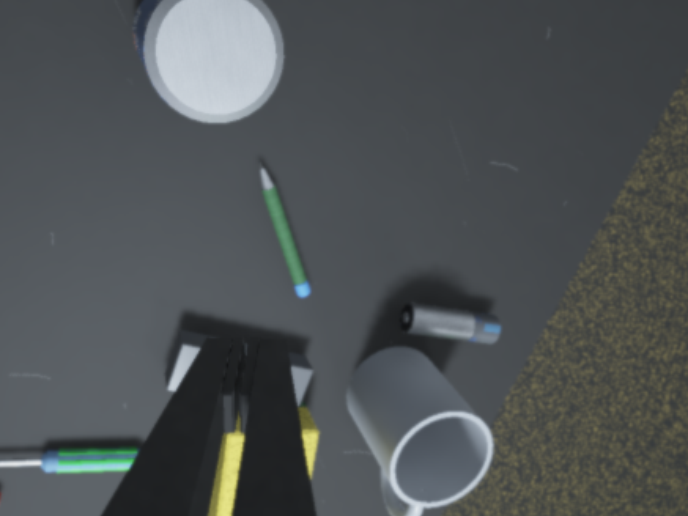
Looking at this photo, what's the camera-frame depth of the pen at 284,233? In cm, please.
42.7 centimeters

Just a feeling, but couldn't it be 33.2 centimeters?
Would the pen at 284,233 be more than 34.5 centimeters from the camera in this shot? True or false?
true

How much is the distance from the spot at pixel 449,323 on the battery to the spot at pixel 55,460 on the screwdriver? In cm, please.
26.8 centimeters

